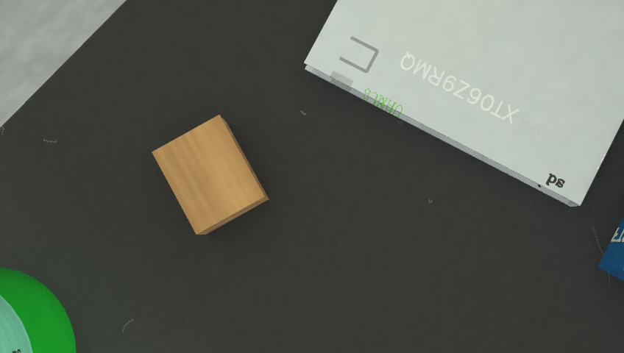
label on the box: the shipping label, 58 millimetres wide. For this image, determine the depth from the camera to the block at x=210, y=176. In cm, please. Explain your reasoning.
True size ~ 3.2 cm
Opposite edges: (175, 195), (244, 156)
Size in the image = sqrt((244 - 175)**2 + (195 - 156)**2) = 79 px
Focal length ~ 660 px
Depth = focal length * true size / size in the image = 660 * 3.2 / 79 = 26.7 cm
